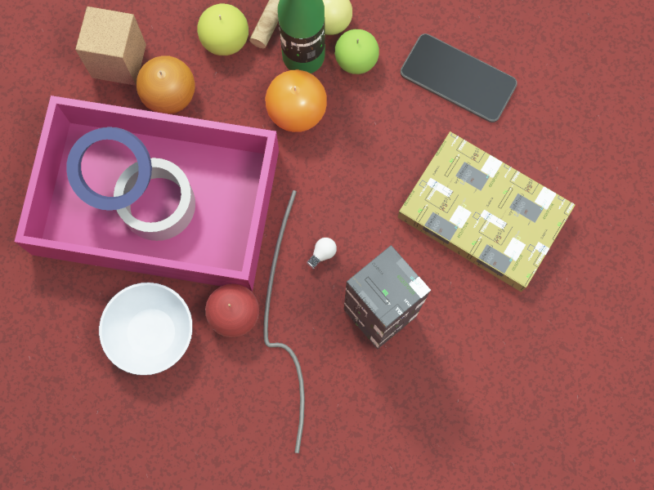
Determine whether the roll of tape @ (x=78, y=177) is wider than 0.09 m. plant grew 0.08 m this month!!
Yes.
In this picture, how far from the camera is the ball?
1.33 m.
